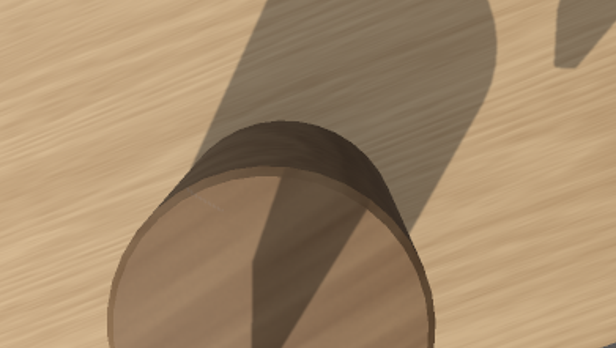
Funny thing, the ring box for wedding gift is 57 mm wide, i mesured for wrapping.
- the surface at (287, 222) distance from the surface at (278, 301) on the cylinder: 12 mm
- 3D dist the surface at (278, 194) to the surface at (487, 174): 73 mm
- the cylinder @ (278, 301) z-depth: 116 mm
